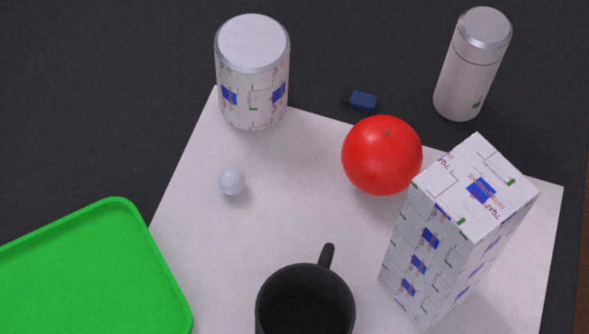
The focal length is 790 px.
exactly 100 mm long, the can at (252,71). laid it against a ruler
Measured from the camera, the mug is 595 mm away.
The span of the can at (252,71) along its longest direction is 100 mm.
